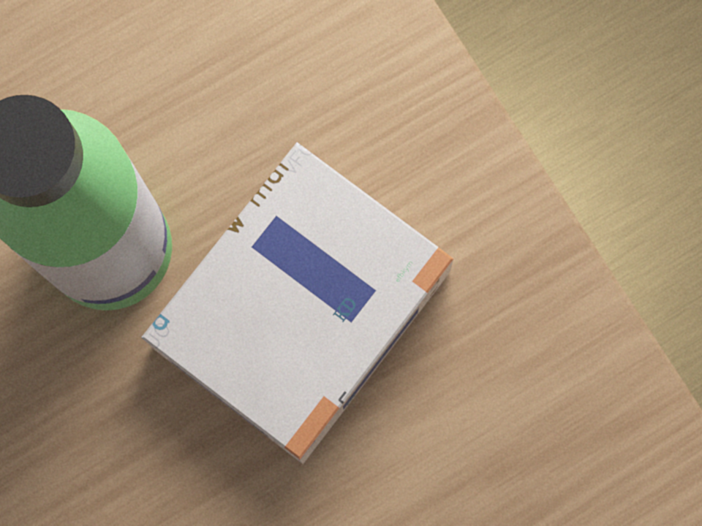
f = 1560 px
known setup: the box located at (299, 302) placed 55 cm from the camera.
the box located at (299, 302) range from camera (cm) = 55
